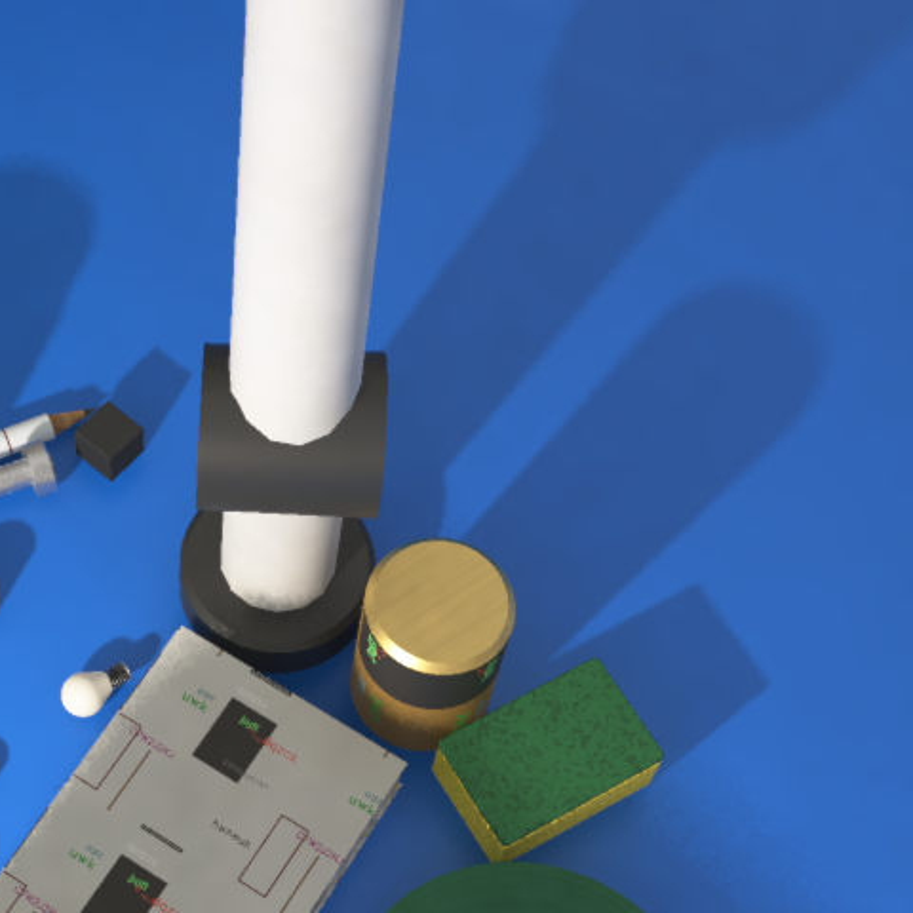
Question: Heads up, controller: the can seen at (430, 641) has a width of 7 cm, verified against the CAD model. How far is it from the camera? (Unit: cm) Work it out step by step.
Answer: Real size = 7.0 cm (given)
Edges: (359, 622), (499, 666)
Apparent size = sqrt((499 - 359)^2 + (666 - 622)^2) = 147 px
Focal length ≈ 2310 px
Distance from the camera = focal length * real size / apparent size = 2310 * 7.0 / 147 = 110.0 cm
